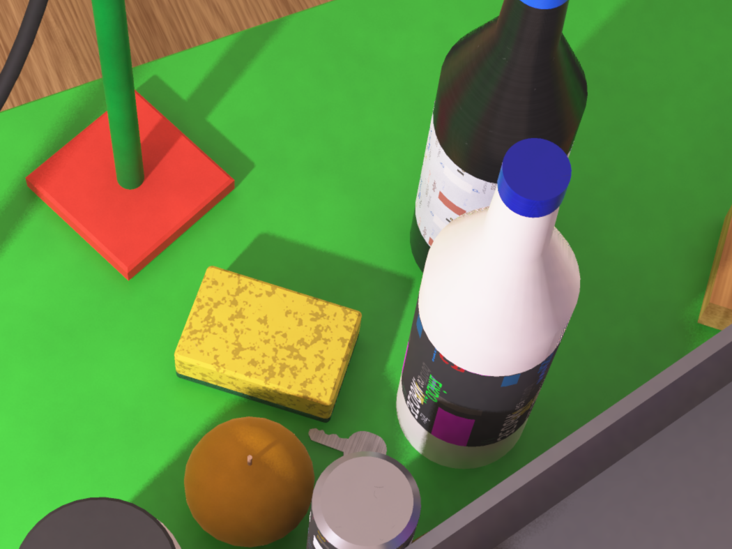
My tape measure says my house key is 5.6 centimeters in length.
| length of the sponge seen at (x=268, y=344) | 9.3 centimeters |
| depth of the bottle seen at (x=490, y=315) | 86.3 centimeters |
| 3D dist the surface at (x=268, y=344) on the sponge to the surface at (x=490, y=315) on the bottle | 20.7 centimeters |
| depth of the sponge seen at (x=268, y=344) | 102.8 centimeters |
